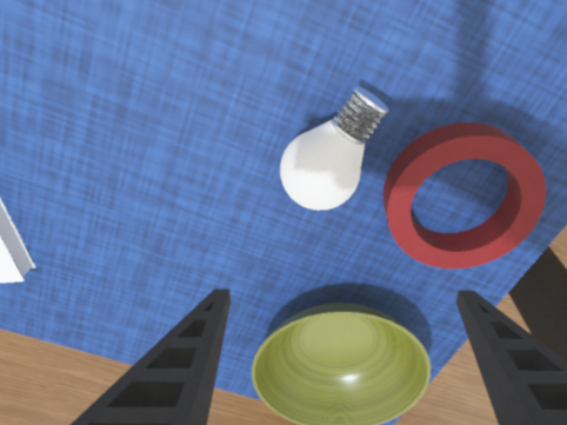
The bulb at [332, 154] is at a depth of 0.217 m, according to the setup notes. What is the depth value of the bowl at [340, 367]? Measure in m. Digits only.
0.353

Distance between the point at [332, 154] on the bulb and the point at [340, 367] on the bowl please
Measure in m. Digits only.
0.207

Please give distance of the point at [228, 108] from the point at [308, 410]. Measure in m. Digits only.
0.24

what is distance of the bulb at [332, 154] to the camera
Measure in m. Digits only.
0.217

